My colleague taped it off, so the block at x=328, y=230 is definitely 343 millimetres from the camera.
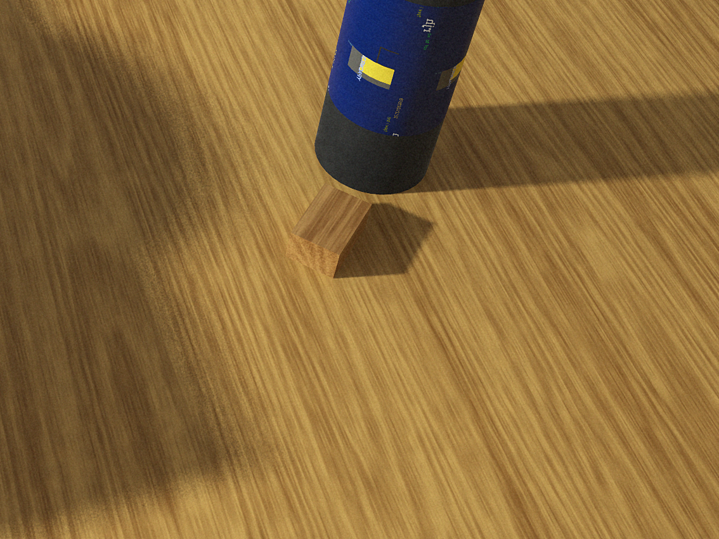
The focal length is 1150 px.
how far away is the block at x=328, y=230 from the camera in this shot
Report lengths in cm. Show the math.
Depth: about 34.3 cm (given)
Answer: 34.3 cm
